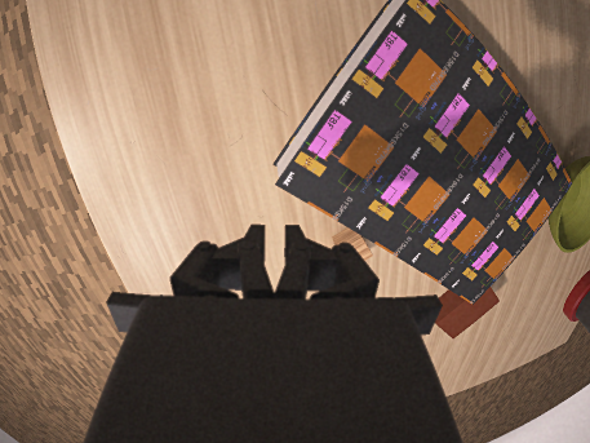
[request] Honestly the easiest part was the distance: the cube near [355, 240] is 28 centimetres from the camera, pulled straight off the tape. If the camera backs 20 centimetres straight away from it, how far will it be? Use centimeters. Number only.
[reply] 48
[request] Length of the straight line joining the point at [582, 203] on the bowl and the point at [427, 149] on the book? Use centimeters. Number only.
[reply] 32.1
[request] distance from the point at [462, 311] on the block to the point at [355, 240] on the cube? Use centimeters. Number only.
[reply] 19.5
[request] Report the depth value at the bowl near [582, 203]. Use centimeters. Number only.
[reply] 31
